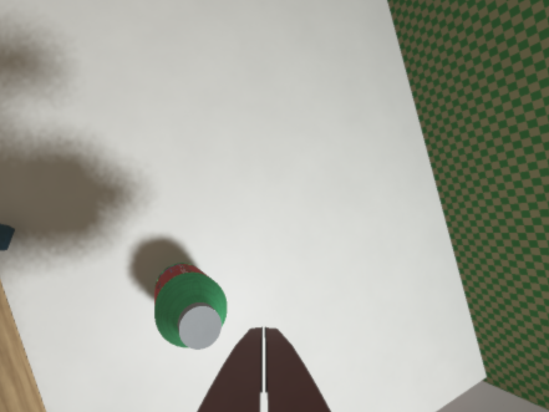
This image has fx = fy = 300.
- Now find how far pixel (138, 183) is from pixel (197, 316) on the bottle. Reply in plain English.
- Between pixel (197, 316) on the bottle and pixel (138, 183), the distance is 8.3 in.
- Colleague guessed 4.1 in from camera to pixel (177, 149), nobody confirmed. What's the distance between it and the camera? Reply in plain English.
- Pixel (177, 149) sits 14.7 in from the camera.
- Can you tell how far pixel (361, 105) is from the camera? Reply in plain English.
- The camera depth at pixel (361, 105) is 19.3 in.
